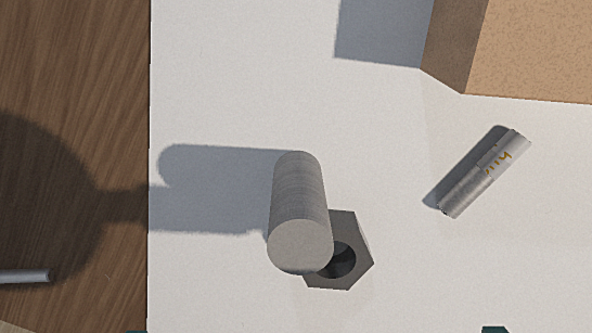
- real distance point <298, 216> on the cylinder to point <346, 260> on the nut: 7.5 cm
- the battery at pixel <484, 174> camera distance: 17 cm
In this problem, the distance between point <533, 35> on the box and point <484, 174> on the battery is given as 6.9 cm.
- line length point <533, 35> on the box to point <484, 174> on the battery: 6.9 cm
